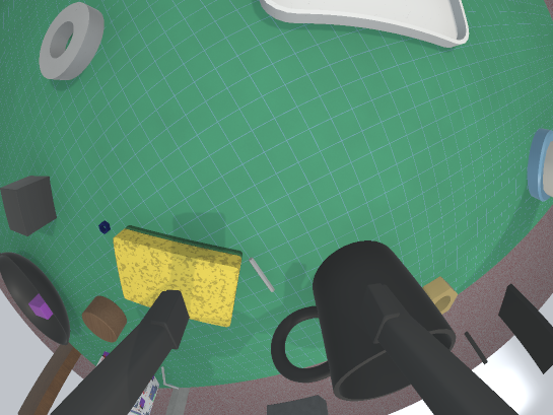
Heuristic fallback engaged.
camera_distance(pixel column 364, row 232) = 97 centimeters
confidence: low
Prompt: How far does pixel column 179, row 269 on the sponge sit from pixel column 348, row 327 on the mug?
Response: Around 11.2 centimeters.

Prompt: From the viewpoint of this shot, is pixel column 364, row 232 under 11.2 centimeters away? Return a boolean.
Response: False

